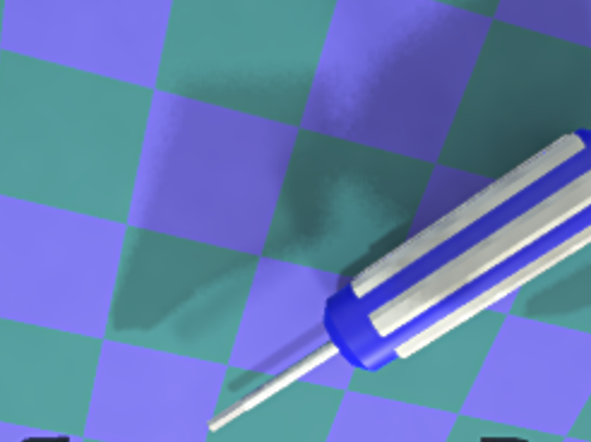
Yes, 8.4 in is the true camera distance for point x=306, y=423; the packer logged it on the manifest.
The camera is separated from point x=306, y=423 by 8.4 in.
